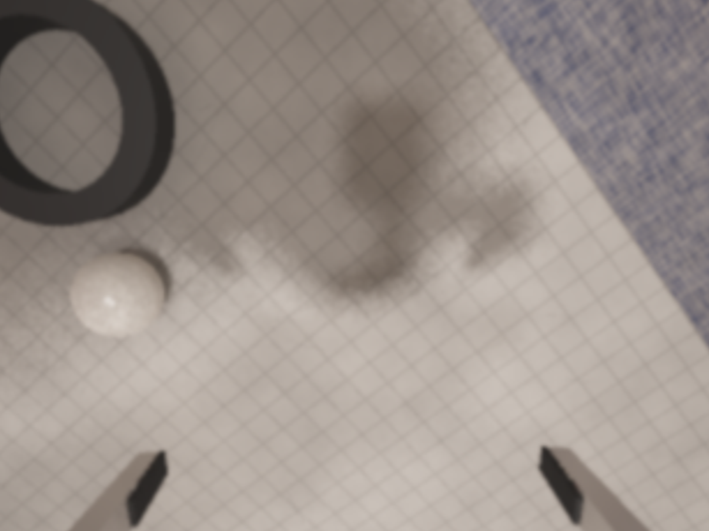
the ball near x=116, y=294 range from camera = 20.1cm.
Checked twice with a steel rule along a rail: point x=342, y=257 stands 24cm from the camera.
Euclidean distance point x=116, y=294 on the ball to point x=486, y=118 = 19.8cm.
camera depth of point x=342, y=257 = 24cm.
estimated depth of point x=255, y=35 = 21.6cm.
